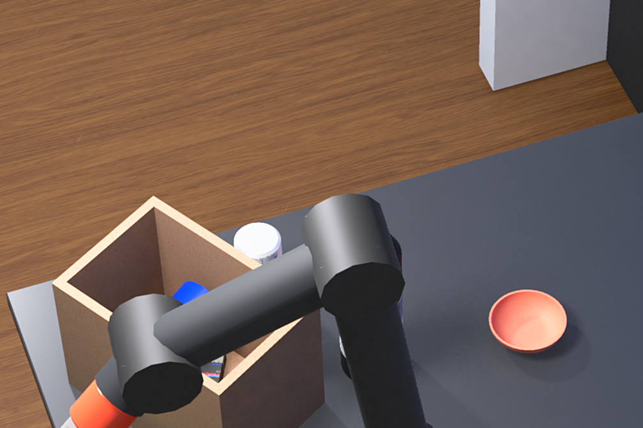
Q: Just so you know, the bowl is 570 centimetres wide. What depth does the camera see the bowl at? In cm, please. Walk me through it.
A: 570 centimetres can't be right, so I'll go by the picture.
Real size ≈ 10.8 cm
Opposite edges: (489, 321), (566, 321)
Size in the image = 566 - 489 = 77 px
Focal length ≈ 2670 px
Distance from the camera = focal length · real size / size in the image = 2670 · 10.8 / 77 = 374.5 cm
